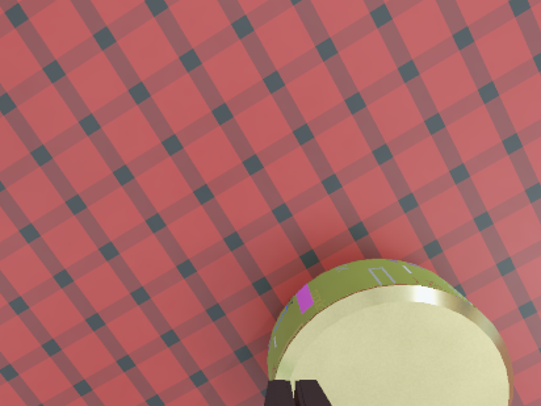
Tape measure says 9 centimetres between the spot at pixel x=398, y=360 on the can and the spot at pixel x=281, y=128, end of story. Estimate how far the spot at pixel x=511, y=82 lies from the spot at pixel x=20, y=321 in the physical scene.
20.8 centimetres.
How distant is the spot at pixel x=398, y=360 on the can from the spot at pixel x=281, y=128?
9 centimetres.
